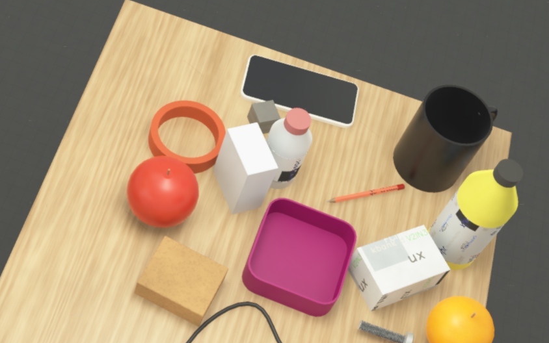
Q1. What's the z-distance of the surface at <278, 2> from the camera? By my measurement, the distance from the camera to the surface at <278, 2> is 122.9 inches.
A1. 122.9 inches.

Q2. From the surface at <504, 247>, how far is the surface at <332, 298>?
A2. About 58.7 inches.

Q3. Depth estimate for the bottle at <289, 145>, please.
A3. About 57 inches.

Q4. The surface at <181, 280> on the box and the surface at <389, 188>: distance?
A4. About 14.3 inches.

